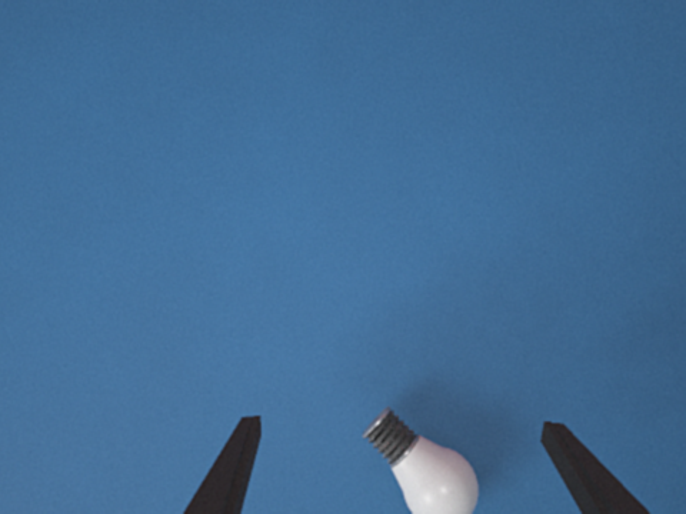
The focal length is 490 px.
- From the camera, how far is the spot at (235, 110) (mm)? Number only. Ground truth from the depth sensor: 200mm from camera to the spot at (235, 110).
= 200
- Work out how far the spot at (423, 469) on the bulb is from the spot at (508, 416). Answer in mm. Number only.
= 41
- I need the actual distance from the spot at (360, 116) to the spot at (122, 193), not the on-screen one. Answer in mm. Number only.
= 99
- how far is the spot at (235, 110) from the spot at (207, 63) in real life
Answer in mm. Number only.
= 26
